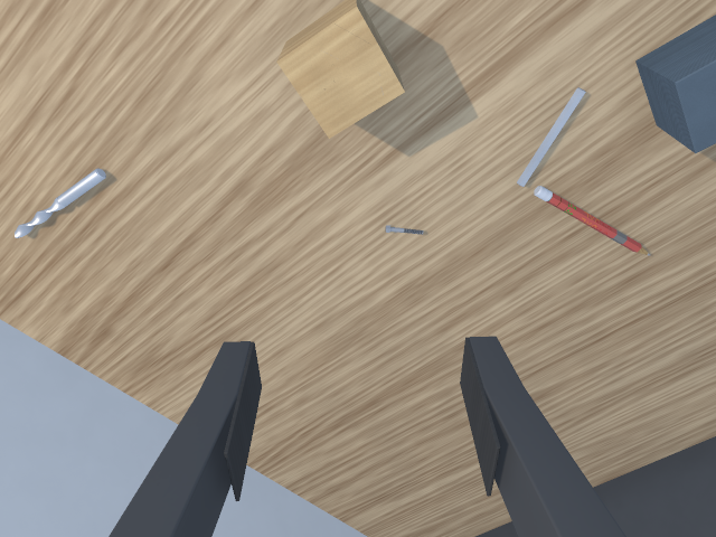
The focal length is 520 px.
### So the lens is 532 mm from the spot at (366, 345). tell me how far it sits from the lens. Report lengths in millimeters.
It's 532 mm away.

